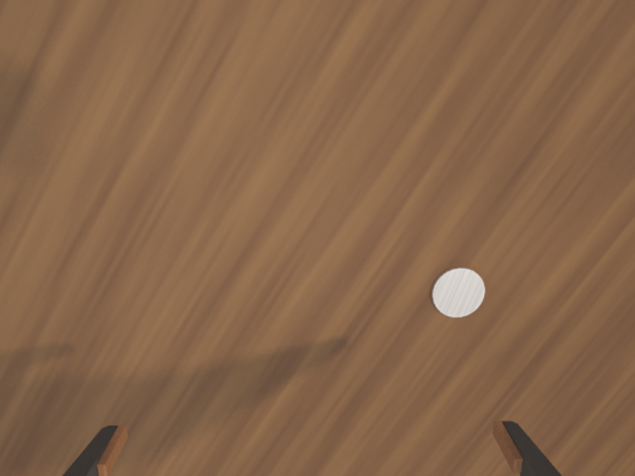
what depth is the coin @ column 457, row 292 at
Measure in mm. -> Its depth is about 217mm.
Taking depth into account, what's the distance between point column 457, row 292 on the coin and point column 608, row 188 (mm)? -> Around 74mm, point to point.
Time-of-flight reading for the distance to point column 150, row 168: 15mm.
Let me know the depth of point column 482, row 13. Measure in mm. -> Point column 482, row 13 sits about 189mm away.
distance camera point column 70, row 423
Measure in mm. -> Approximately 227mm.
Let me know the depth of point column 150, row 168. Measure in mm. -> It looks closer to 197mm, so I'd double-check that 15mm.
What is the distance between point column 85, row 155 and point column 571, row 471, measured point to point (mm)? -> approx 263mm
